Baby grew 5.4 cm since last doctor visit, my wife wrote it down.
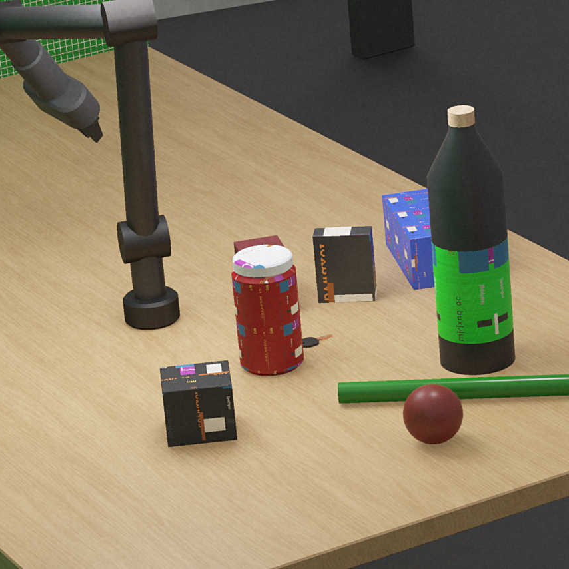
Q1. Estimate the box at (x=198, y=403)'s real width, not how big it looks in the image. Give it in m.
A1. 0.08 m

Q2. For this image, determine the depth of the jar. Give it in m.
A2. 3.63 m

